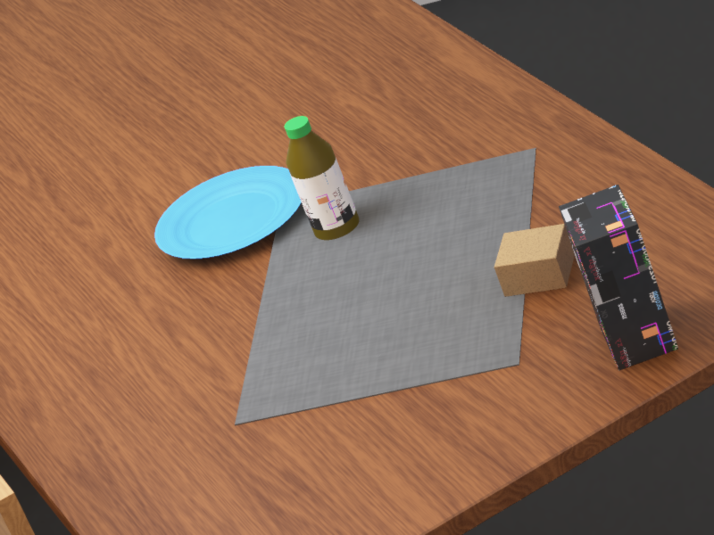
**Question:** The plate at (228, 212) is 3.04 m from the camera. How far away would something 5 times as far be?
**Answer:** That comes to 15.2 m.

